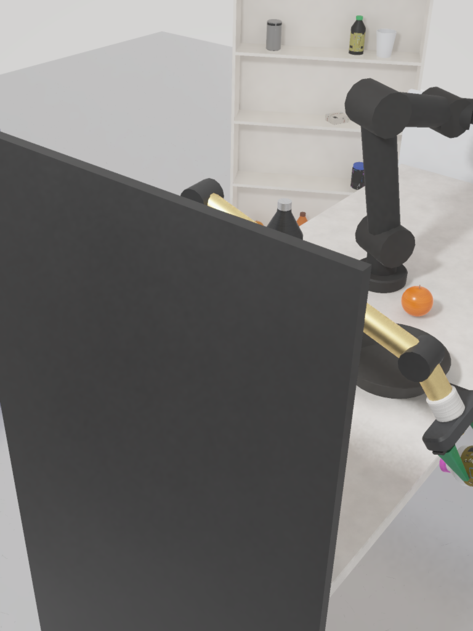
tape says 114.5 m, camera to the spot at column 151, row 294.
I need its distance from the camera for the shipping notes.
It looks closer to 114.5 centimetres, so I'd double-check that 114.5 m.
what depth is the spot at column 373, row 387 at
161.4 centimetres.
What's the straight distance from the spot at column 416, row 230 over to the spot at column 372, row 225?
About 40.7 centimetres.
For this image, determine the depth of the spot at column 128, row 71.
It's roughly 646.7 centimetres from the lens.
